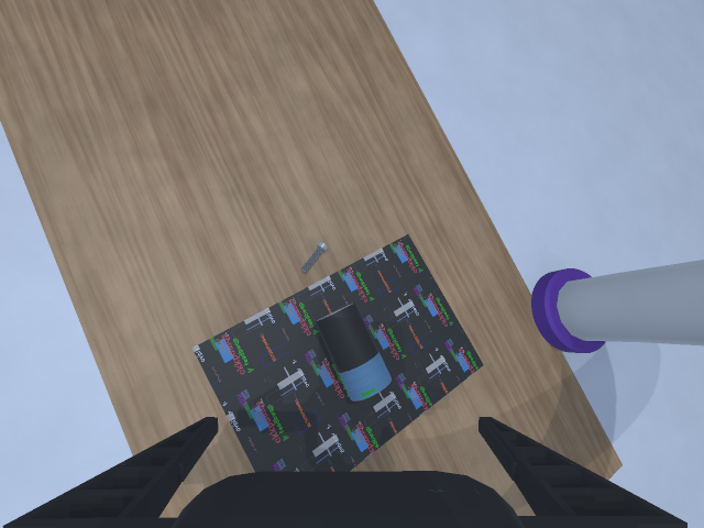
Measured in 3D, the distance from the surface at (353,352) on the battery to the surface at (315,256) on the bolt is 4 in.
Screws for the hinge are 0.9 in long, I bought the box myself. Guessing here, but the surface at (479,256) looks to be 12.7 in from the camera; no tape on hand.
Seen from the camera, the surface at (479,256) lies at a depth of 13.1 in.
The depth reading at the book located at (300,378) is 9 in.
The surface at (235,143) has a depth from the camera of 11.4 in.
